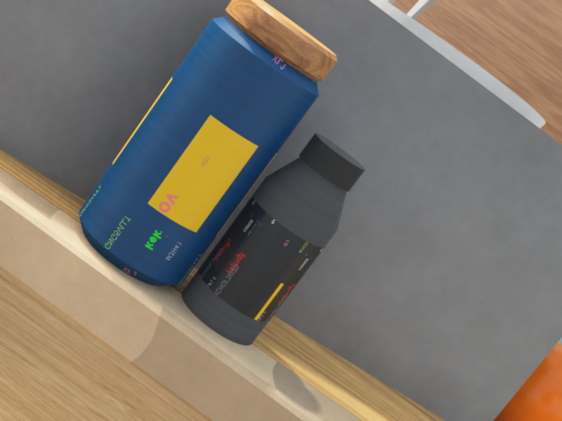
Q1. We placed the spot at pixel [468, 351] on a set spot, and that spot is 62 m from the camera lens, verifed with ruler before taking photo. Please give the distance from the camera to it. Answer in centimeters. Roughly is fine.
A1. 62 m can't be right. It looks like about 62 cm.

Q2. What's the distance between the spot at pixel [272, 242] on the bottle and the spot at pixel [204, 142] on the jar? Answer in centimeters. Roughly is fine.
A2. approx. 6 cm

